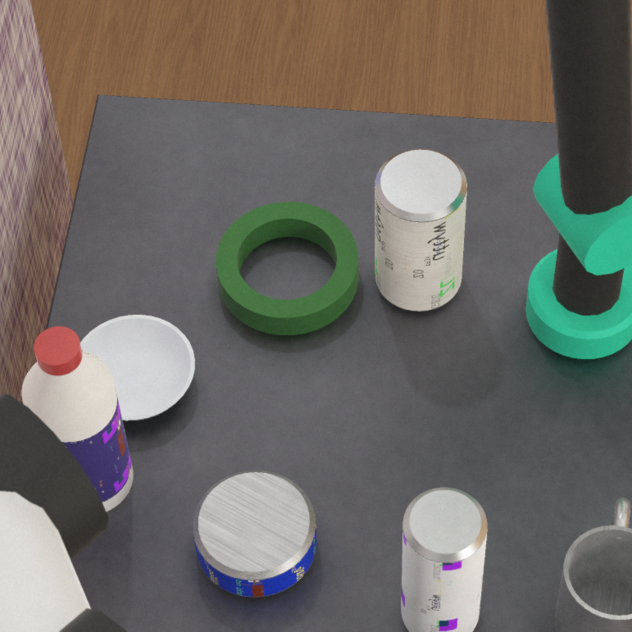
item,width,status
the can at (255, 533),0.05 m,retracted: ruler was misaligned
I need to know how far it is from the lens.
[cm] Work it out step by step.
Real span ≈ 8.4 cm
Opposite edges: (194, 538), (316, 529)
Span in pixels = √((316 - 194)² + (538 - 529)²) = 122 px
Focal length ≈ 1930 px
Depth = focal length · real span / span in pixels = 1930 · 8.4 / 122 = 132.9 cm
